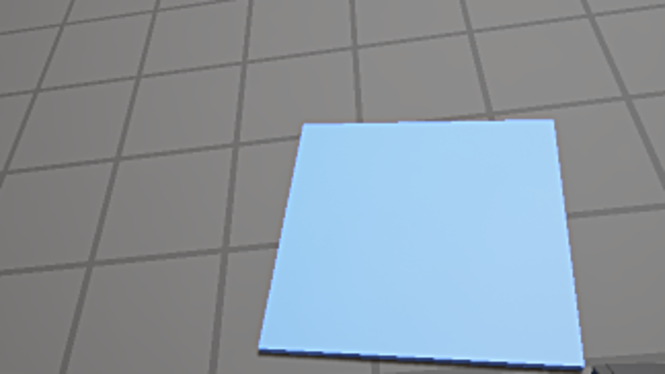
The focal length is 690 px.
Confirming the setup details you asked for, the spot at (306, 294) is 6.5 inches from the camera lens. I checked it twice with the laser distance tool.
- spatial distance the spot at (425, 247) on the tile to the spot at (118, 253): 3.2 inches.
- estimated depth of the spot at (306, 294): 6.5 inches.
